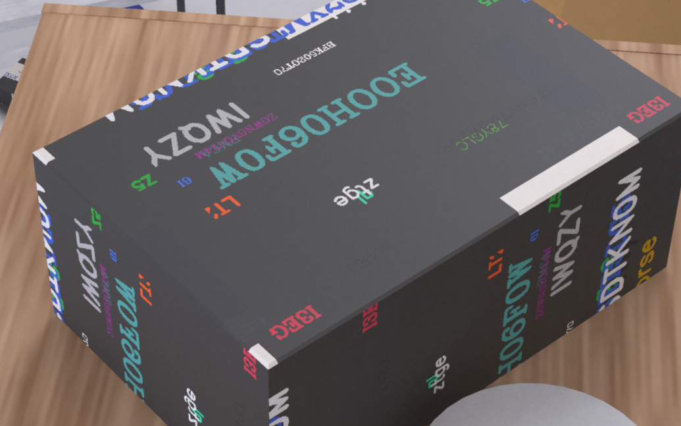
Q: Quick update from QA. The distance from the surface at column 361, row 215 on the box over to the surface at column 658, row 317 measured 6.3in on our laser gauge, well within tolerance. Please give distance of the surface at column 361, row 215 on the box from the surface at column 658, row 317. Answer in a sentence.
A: From the surface at column 361, row 215 on the box to the surface at column 658, row 317 it is 6.3in.
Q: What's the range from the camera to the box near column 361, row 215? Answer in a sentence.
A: The distance between the lens and the box near column 361, row 215 is 27in.
